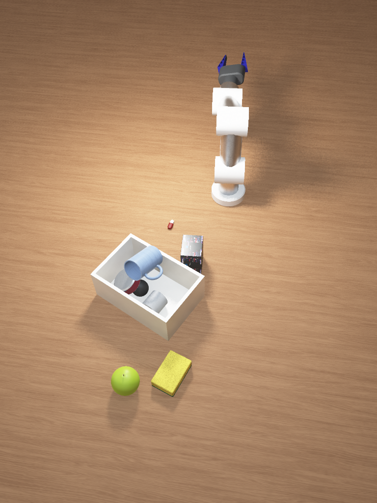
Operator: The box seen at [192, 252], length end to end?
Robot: 0.11 meters
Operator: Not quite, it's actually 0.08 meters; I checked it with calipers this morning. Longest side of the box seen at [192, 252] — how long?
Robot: 0.08 meters
